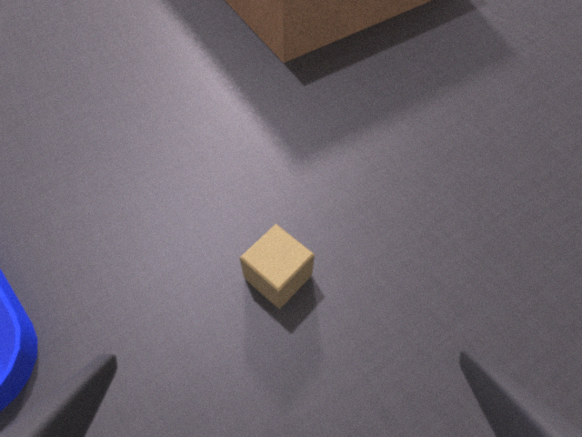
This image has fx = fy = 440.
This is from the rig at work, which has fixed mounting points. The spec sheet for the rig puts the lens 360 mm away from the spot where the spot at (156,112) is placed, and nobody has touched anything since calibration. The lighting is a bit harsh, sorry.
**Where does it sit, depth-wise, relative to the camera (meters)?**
The depth is 0.36 meters.

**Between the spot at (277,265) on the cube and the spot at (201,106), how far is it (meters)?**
It comes to 0.177 meters.

